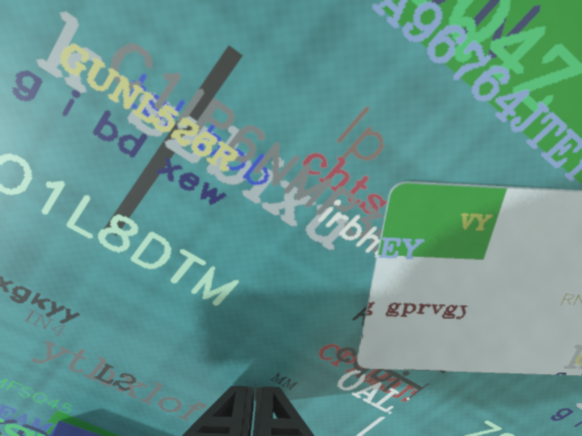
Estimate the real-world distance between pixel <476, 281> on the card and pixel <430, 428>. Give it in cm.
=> 5.5 cm
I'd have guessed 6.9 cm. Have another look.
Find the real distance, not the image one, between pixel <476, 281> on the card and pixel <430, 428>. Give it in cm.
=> 5.5 cm
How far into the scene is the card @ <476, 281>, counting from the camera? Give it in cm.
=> 11.6 cm
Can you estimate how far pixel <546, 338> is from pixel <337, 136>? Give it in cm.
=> 7.7 cm
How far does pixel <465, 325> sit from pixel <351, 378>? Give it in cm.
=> 3.3 cm
